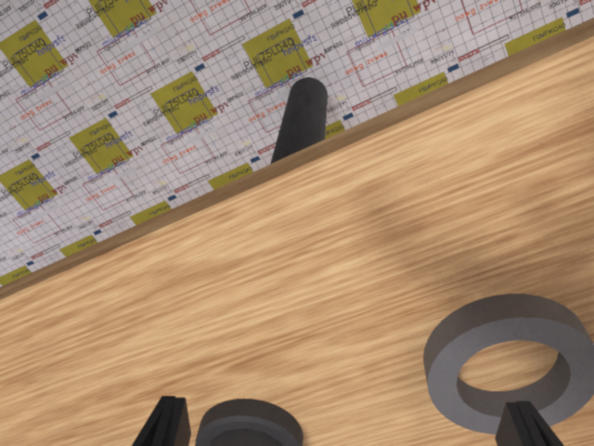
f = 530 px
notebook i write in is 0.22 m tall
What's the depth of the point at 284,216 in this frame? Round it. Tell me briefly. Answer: Roughly 0.34 m.
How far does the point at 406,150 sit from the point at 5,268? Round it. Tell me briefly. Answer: Around 1.57 m, point to point.
